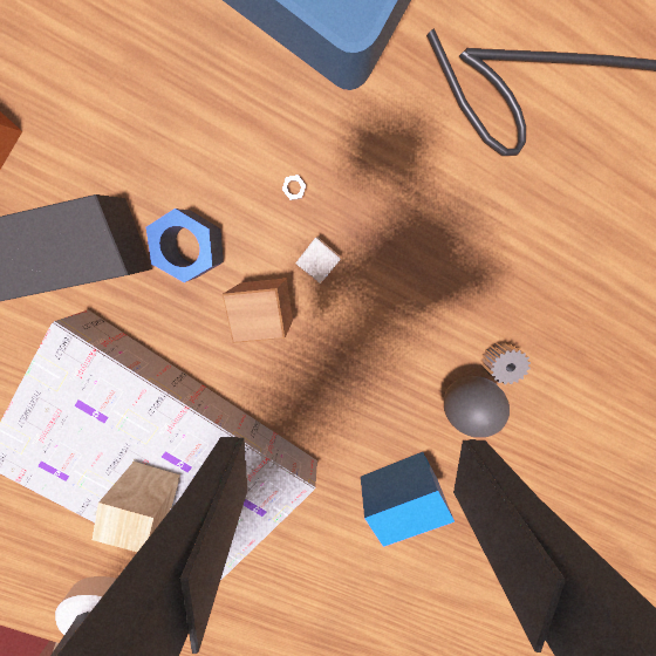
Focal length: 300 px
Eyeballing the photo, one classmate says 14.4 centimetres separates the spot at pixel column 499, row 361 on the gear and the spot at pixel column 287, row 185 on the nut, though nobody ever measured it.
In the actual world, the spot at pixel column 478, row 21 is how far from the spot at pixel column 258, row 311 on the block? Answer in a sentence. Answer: My estimate is 20 centimetres.
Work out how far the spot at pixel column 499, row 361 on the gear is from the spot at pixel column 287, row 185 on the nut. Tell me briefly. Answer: Close to 18.5 centimetres.
